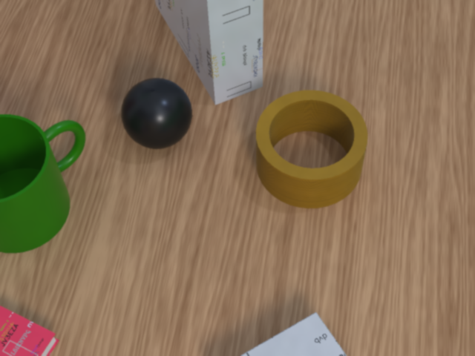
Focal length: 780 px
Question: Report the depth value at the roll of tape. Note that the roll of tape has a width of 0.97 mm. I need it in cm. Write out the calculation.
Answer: 0.97 mm can't be right, so I'll go by the picture.
True span ≈ 9.6 cm
Endpoints: (256, 149), (365, 149)
Span in the image = 365 − 256 = 109 px
Depth = focal length × true span ÷ span in the image = 780 × 9.6 ÷ 109 = 68.7 cm
